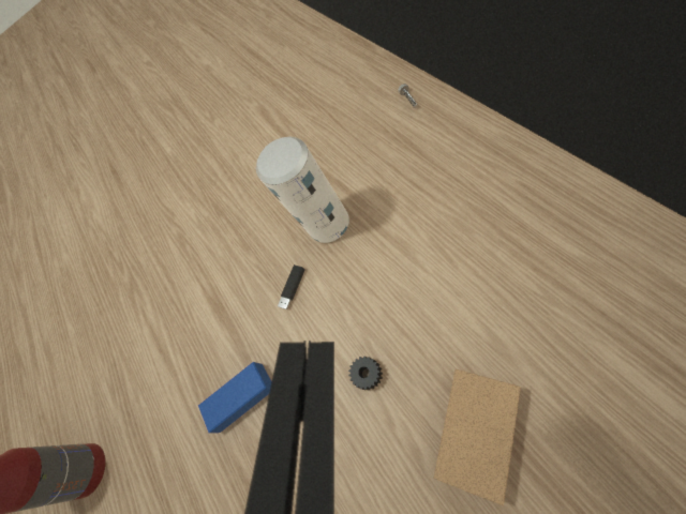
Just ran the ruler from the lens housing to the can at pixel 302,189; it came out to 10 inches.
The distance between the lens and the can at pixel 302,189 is 10 inches.
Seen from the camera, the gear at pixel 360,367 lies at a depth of 10 inches.
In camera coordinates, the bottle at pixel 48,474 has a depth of 11 inches.
